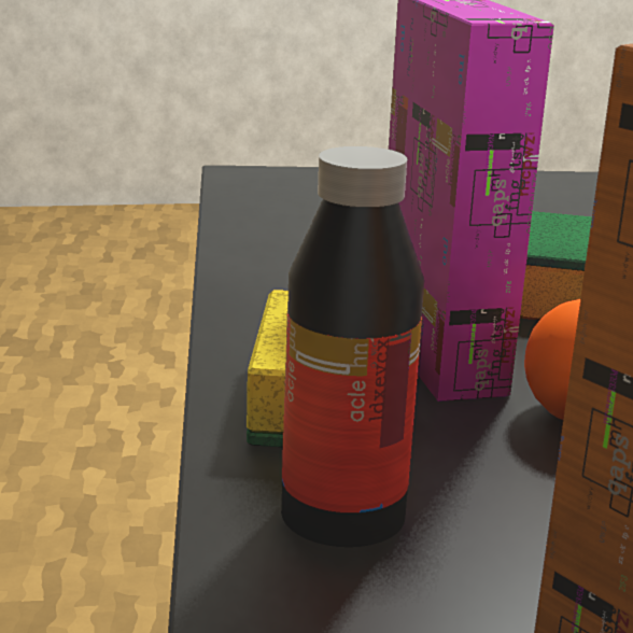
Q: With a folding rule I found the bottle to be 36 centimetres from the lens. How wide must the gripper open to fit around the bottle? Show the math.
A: Depth ≈ 36.0 cm (as stated)
Edge pixels: (286, 343), (417, 349)
Apparent size = √((417 − 286)² + (349 − 343)²) = 131 px
Focal length ≈ 1190 px
Actual size = depth × apparent size ÷ focal length = 36.0 × 131 ÷ 1190 = 4.0 cm
